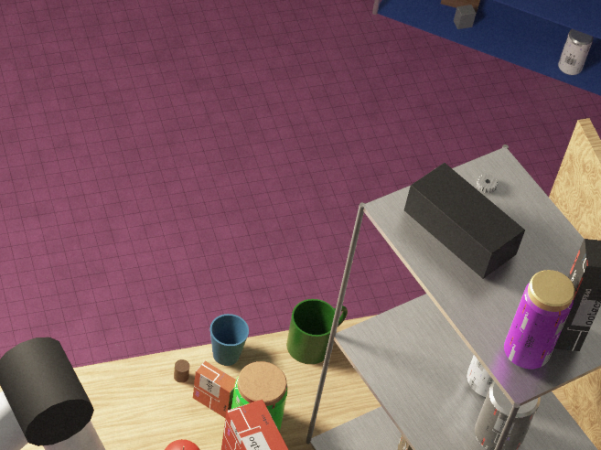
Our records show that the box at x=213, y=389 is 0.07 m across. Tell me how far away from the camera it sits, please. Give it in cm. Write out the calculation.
True span = 7.0 cm (given)
Opposite edges: (195, 377), (232, 399)
Span in pixels = sqrt((232 - 195)^2 + (399 - 377)^2) = 43 px
Focal length ≈ 1590 px
Distance = focal length * true span / span in pixels = 1590 * 7.0 / 43 = 258.8 cm
